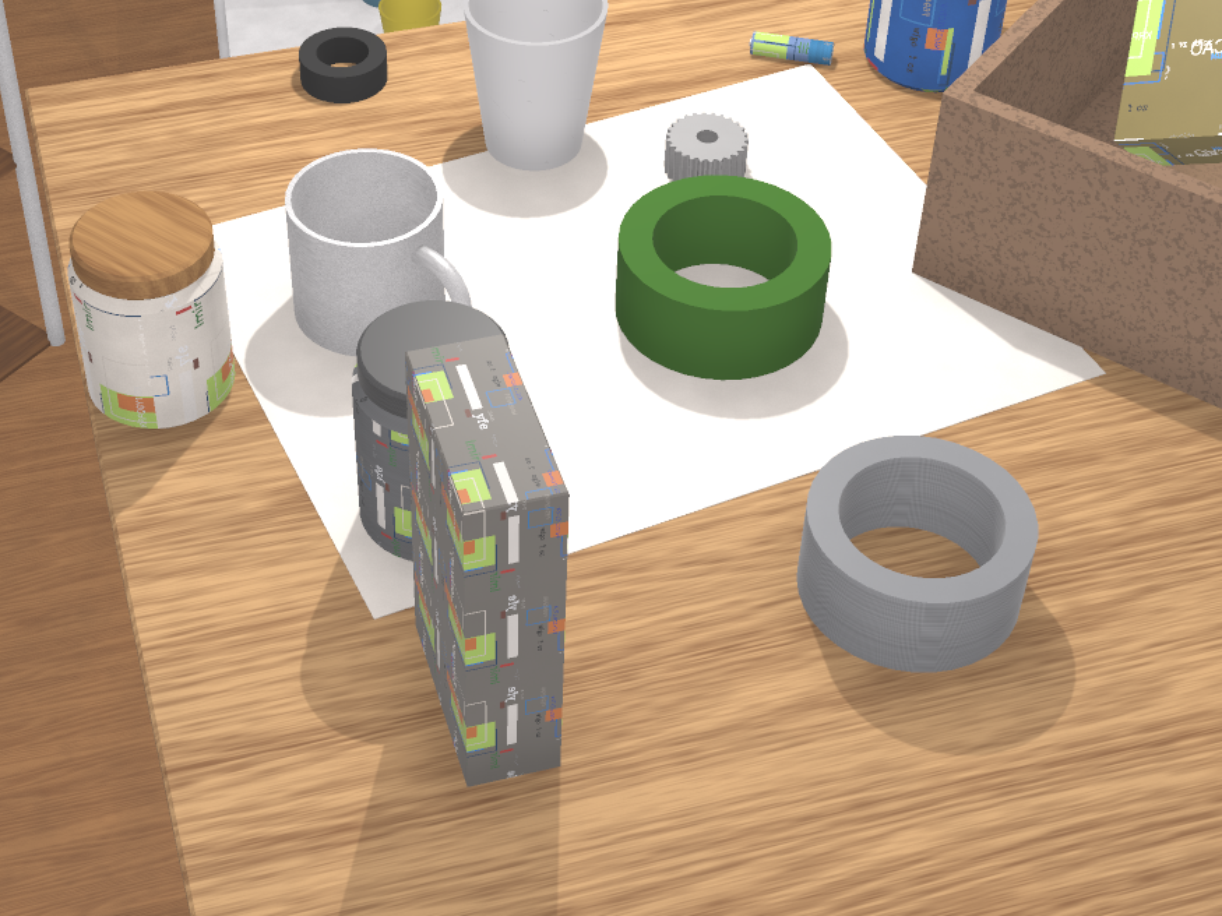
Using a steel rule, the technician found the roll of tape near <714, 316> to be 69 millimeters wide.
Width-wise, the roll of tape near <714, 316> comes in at 69 millimeters.
